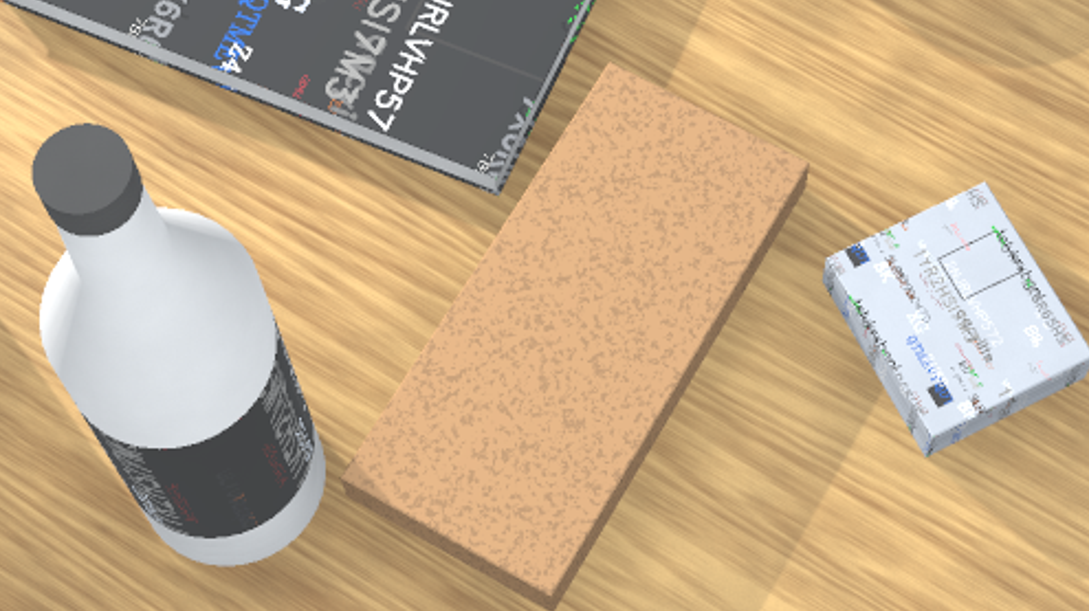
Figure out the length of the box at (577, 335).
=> 21.8 centimetres end to end.
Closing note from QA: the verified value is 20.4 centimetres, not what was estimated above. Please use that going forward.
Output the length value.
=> 20.4 centimetres.
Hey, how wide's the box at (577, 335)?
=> 9.4 centimetres
